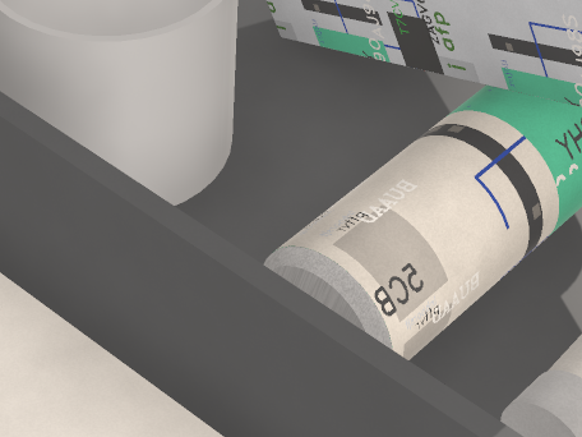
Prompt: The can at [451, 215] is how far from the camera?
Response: About 57.5 cm.

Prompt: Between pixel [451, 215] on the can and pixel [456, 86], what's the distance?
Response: About 13.4 cm.

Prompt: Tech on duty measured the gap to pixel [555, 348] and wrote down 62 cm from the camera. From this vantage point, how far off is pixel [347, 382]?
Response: About 52.4 cm.

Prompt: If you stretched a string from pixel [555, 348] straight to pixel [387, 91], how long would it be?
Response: About 14.1 cm.

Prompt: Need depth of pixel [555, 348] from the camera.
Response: 62 cm.

